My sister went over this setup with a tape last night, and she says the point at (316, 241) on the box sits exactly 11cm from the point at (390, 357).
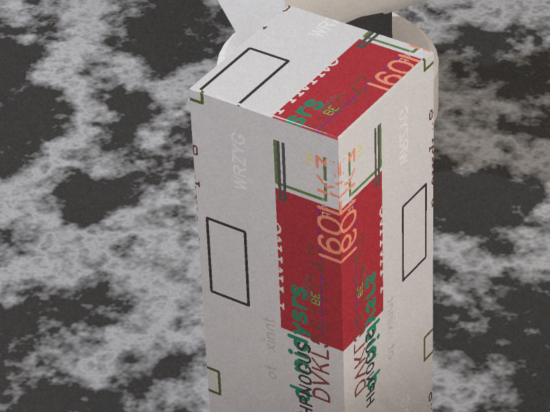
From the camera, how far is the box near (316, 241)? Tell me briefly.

That's 128.1cm.

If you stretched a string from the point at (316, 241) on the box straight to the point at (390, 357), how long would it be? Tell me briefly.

Straight line: 11cm.

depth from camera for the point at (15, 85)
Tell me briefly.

The depth is 175.6cm.

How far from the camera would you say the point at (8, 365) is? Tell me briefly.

The depth is 152cm.

